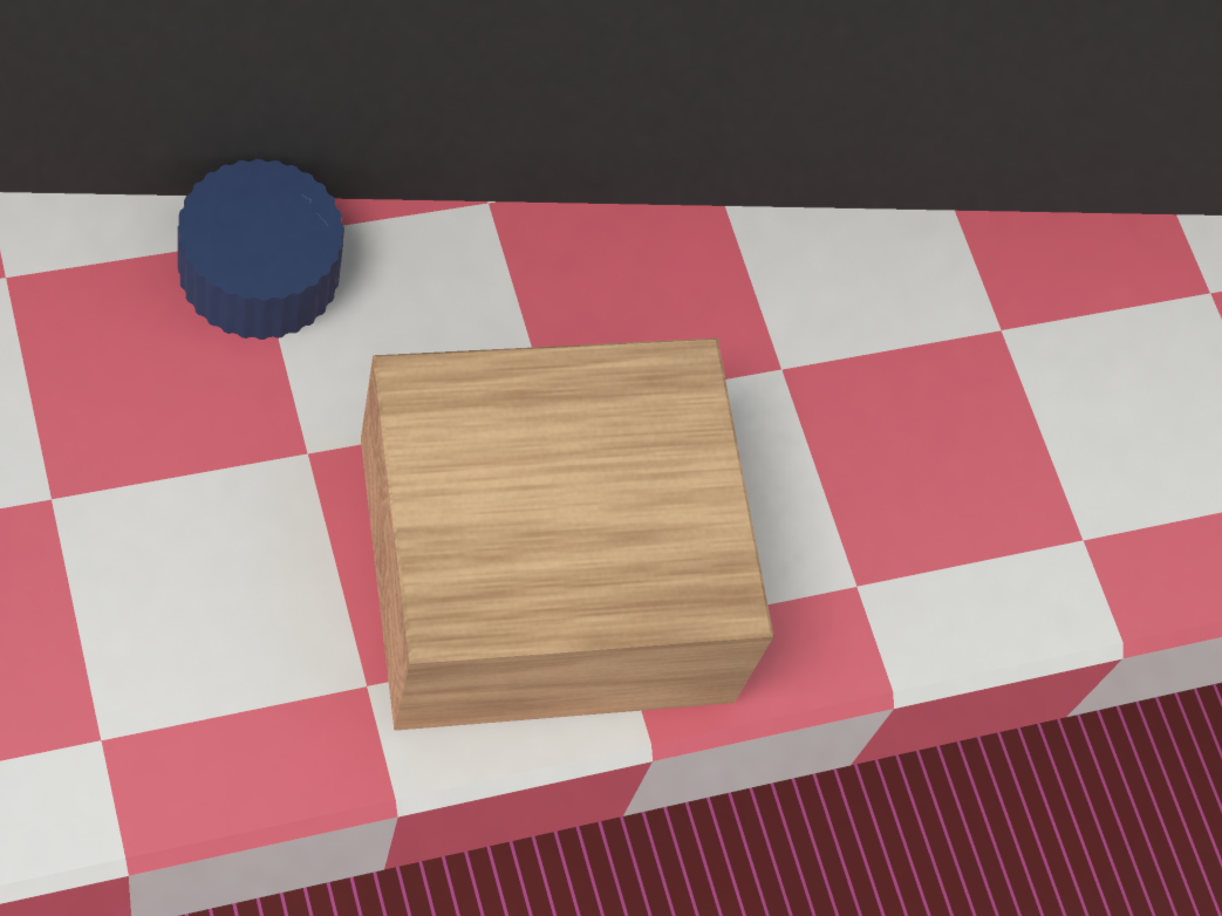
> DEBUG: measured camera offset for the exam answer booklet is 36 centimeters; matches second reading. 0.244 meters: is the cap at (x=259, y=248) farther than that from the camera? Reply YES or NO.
YES
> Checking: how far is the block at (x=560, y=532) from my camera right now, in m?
Maybe 0.326 meters.
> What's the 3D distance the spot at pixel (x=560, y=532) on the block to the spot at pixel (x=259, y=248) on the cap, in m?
That's roughly 0.07 meters.
